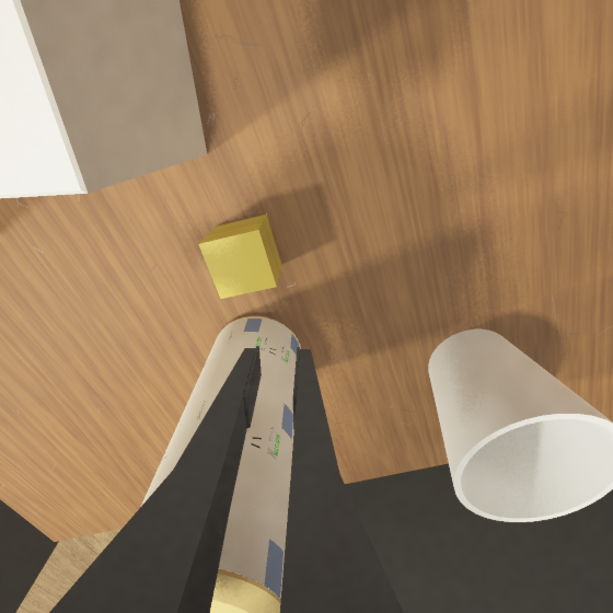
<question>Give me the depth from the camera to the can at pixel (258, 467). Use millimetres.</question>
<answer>116 millimetres</answer>
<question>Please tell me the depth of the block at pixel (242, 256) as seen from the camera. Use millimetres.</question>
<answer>154 millimetres</answer>
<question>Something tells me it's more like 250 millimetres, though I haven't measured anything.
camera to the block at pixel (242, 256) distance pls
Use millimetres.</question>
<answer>154 millimetres</answer>
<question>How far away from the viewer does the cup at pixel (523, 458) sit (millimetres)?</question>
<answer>182 millimetres</answer>
